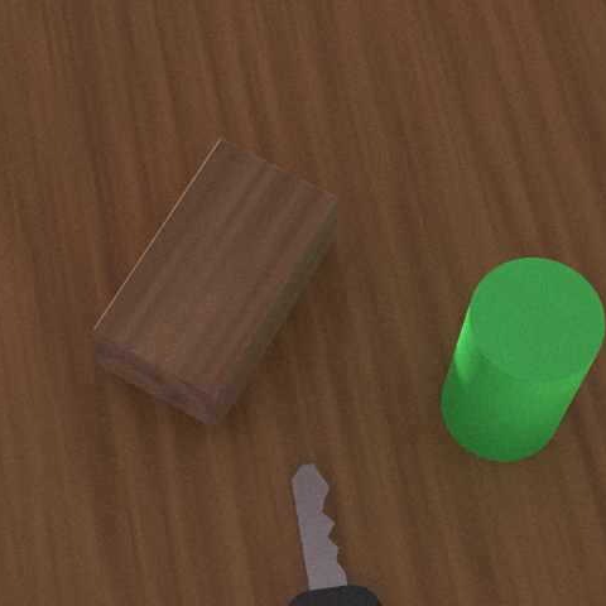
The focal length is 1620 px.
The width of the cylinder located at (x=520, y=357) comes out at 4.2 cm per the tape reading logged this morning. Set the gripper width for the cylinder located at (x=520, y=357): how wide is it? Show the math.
Physical size = 4.2 cm (given)
Answer: 4.2 cm
